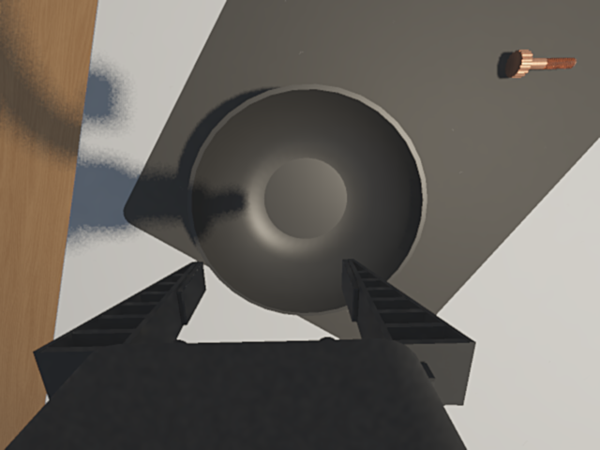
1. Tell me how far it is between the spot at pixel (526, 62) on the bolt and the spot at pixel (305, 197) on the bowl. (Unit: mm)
About 195 mm.
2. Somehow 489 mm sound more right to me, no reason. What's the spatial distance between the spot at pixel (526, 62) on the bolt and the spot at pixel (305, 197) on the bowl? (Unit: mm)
It comes to 195 mm.
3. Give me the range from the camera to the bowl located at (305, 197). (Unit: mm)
Its depth is about 267 mm.
